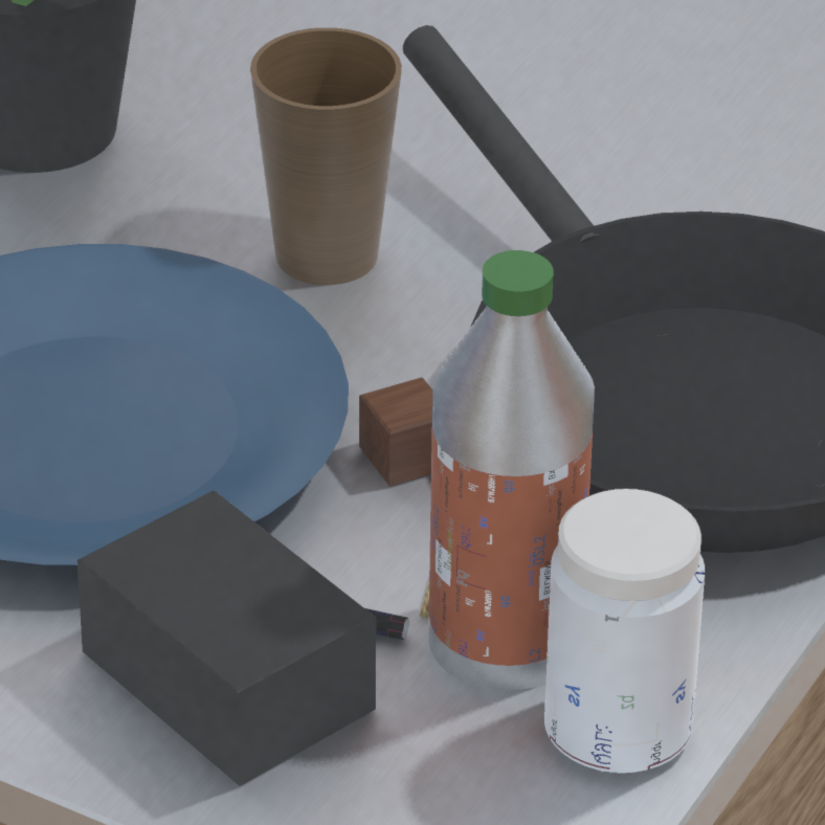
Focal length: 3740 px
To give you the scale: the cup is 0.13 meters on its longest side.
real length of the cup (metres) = 0.13
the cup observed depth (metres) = 1.85
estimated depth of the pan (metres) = 1.86
